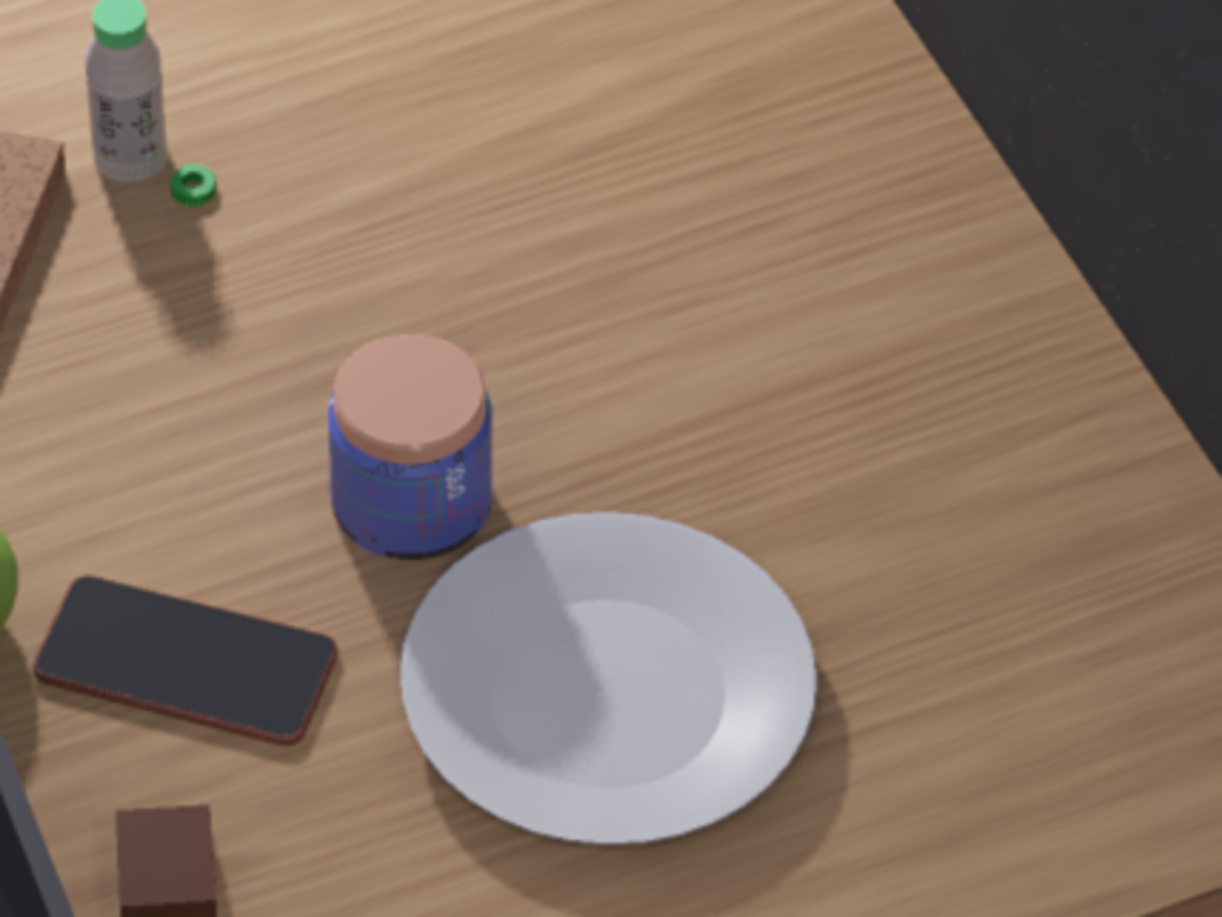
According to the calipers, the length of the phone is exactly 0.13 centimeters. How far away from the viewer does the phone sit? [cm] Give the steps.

0.13 centimeters can't be right, so I'll go by the picture.
Real span ~ 14.9 cm
Endpoints: (53, 625), (321, 694)
Span in pixels = sqrt((321 - 53)**2 + (694 - 625)**2) = 277 px
Focal length ~ 4870 px
Depth = focal length * real span / span in pixels = 4870 * 14.9 / 277 = 262.0 cm
